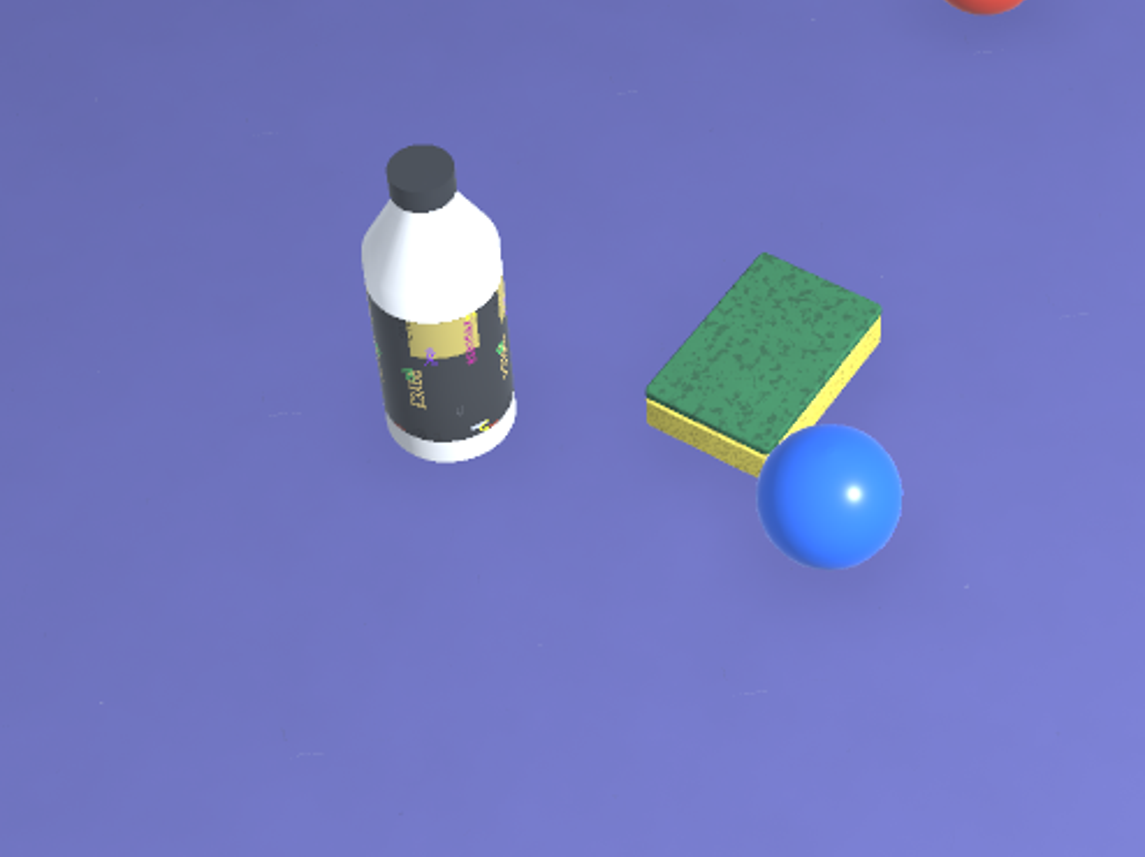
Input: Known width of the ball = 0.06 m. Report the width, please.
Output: 0.06 m
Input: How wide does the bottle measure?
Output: 0.06 m
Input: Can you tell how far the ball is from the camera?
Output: 1.13 m
